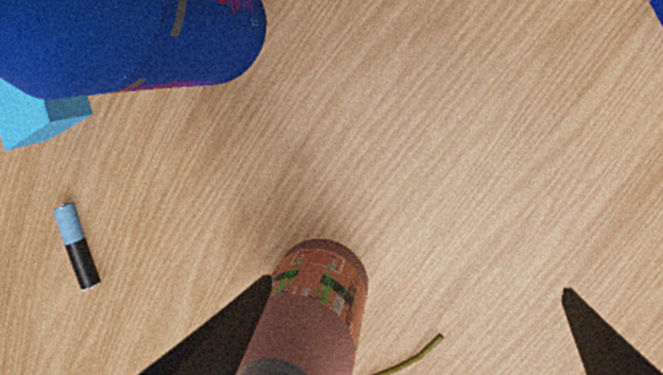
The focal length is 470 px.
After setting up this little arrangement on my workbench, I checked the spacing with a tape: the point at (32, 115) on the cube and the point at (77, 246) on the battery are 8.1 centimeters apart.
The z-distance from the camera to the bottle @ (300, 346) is 15.4 centimeters.
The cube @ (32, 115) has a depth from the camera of 20.7 centimeters.
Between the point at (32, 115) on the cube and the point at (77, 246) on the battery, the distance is 8.1 centimeters.
